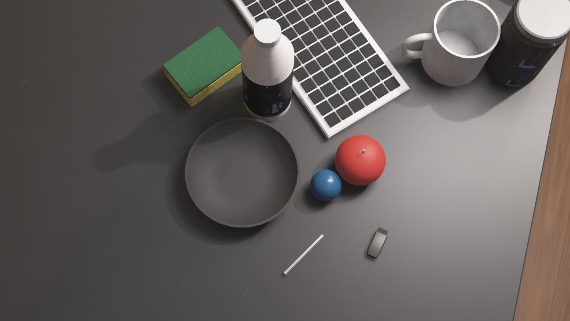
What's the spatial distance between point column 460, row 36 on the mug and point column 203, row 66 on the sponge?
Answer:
approx. 353 millimetres
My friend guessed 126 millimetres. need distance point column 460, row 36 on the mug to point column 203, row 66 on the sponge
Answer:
approx. 353 millimetres
